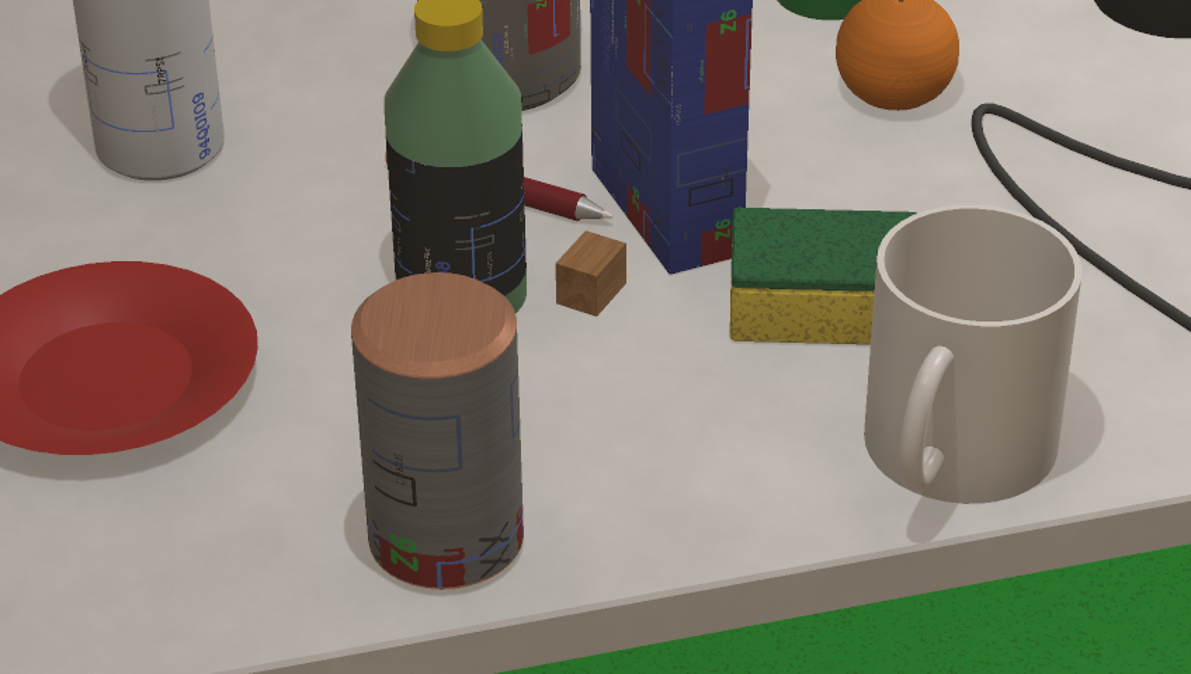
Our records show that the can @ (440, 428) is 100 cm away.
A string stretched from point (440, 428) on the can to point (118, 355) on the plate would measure 23 cm.
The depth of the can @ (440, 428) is 100 cm.
